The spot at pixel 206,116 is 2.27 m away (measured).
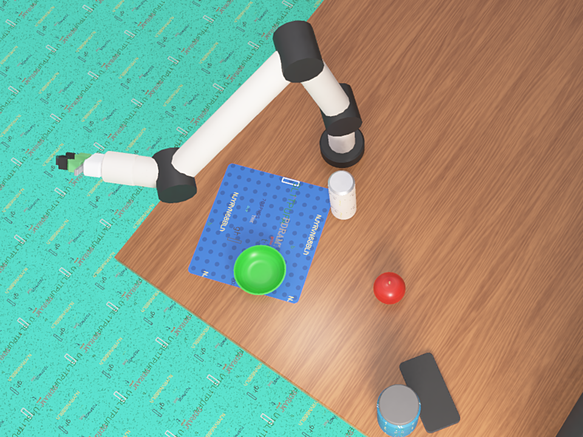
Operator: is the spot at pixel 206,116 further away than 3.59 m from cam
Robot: no
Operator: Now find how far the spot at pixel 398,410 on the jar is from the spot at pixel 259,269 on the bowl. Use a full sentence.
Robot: The Euclidean distance from the spot at pixel 259,269 on the bowl to the spot at pixel 398,410 on the jar measures 0.36 m.
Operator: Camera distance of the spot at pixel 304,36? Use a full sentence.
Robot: The spot at pixel 304,36 sits 1.25 m from the camera.
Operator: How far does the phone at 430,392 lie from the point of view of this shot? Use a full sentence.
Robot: The phone at 430,392 has a depth from the camera of 1.4 m.
